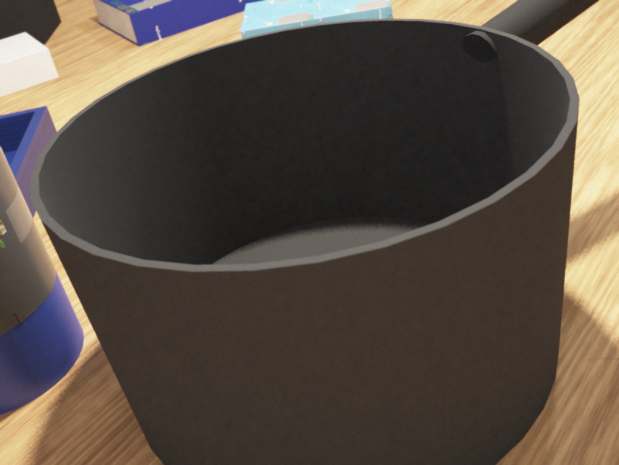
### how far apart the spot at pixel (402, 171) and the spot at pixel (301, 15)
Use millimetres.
The distance from the spot at pixel (402, 171) to the spot at pixel (301, 15) is 220 mm.

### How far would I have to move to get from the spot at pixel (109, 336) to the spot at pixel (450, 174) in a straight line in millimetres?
Measured point to point, the spot at pixel (109, 336) and the spot at pixel (450, 174) are 197 mm apart.

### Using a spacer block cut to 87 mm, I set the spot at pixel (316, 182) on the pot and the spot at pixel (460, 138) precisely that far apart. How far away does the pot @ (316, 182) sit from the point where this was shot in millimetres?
In camera coordinates, the pot @ (316, 182) has a depth of 393 mm.

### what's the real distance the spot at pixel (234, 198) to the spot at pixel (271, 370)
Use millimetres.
The direct distance between the spot at pixel (234, 198) and the spot at pixel (271, 370) works out to 188 mm.

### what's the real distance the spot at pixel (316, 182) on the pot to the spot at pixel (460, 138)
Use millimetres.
The segment joining the spot at pixel (316, 182) on the pot and the spot at pixel (460, 138) has a length of 87 mm.

